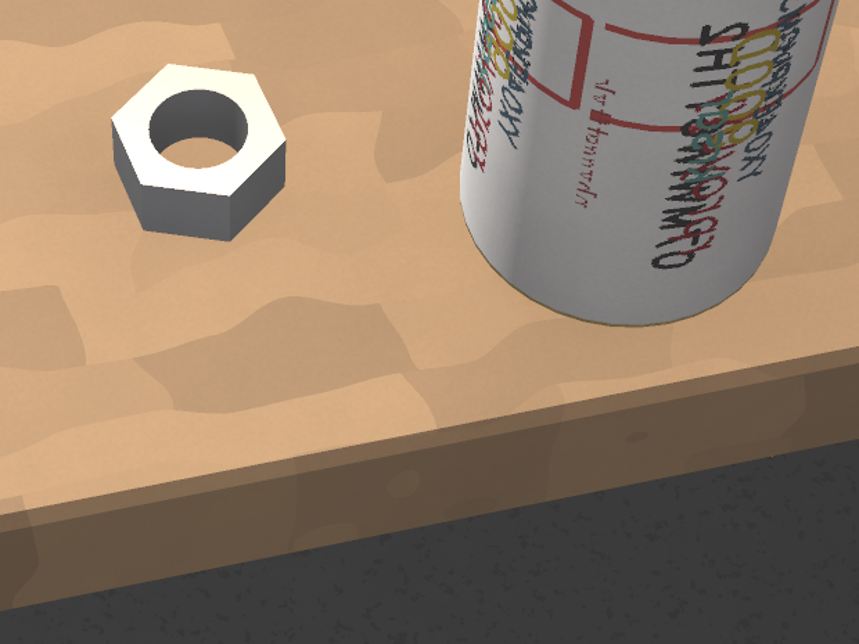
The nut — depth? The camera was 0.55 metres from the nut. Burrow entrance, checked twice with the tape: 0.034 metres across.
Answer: 0.55 metres
